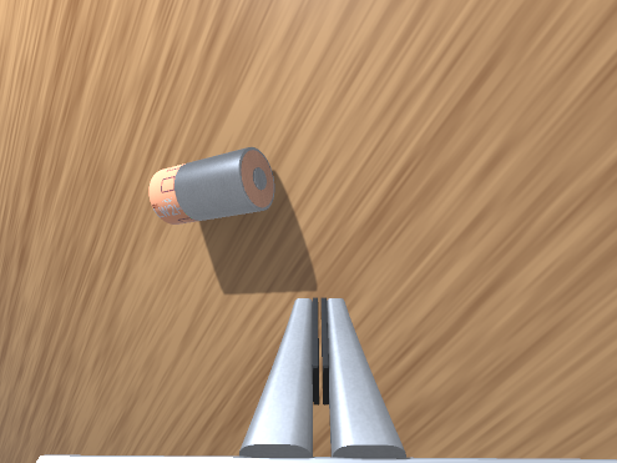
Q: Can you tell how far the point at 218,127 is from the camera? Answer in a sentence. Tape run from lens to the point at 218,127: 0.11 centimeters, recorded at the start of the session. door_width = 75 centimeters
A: It looks closer to 20 centimeters, so I'd double-check that 0.11 centimeters.
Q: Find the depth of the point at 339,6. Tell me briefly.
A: About 16 centimeters.
